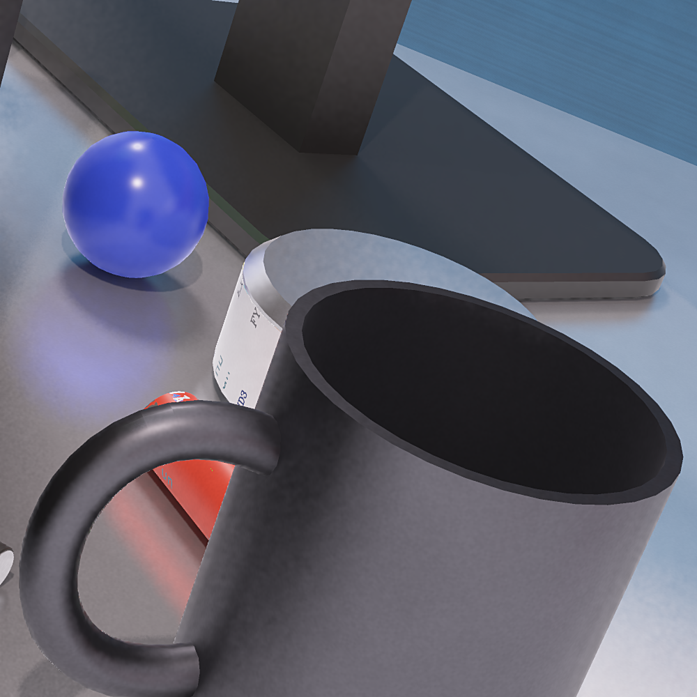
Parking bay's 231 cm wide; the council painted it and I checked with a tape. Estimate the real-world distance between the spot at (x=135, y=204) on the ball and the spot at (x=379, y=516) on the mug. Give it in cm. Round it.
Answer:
22
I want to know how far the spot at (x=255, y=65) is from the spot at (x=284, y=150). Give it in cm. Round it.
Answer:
4
